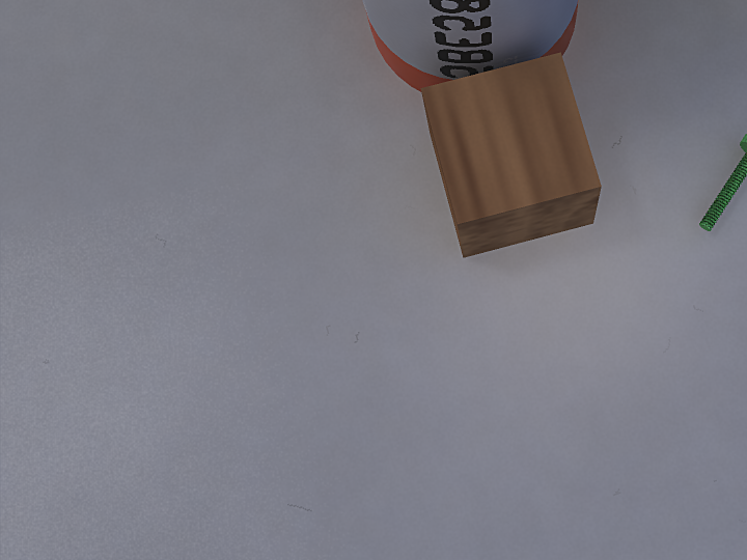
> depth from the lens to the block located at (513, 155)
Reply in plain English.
About 26.1 centimeters.
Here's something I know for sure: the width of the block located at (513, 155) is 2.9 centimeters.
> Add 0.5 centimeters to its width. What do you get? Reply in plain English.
It works out to 3.4 centimeters.
